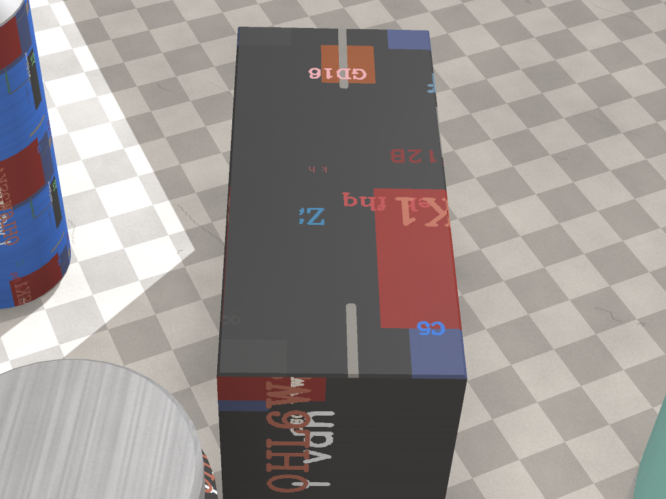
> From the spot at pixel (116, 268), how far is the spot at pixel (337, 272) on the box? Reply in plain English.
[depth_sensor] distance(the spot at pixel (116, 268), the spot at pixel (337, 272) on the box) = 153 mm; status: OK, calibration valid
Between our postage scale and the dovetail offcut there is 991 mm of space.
I get 153 mm.
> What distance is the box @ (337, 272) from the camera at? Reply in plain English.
The camera is 374 mm from the box @ (337, 272).
